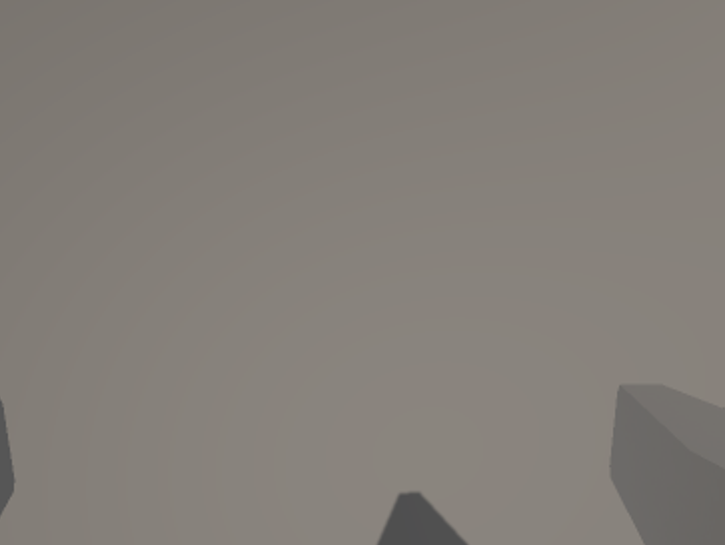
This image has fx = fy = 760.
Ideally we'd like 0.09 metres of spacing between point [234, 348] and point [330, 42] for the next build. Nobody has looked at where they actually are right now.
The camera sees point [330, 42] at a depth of 0.27 metres.
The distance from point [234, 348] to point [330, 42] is 0.11 metres.
